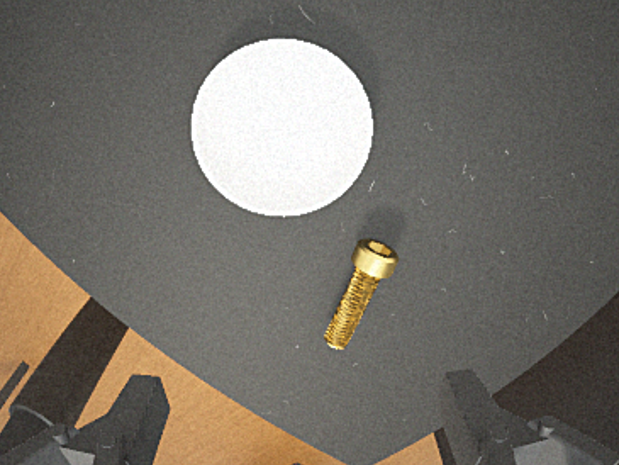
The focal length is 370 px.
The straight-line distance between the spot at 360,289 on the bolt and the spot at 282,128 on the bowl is 0.12 metres.
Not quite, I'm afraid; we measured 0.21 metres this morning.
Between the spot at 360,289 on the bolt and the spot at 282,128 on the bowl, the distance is 0.21 metres.
